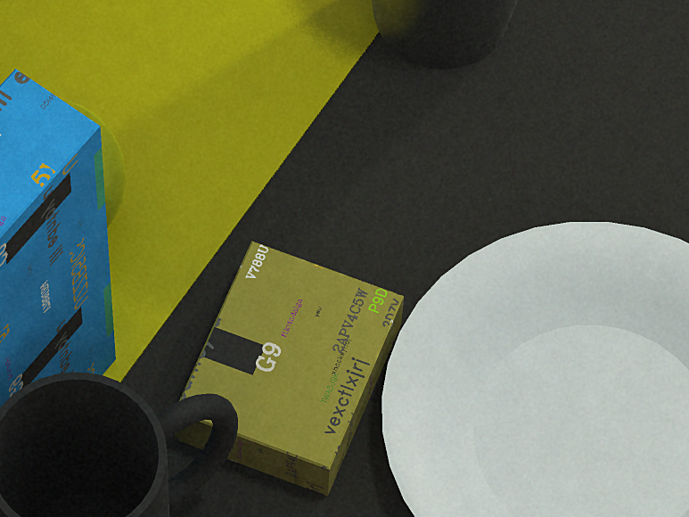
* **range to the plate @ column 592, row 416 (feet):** 4.7
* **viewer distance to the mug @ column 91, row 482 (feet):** 4.6
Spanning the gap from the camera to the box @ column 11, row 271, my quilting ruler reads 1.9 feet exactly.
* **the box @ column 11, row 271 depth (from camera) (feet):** 1.9
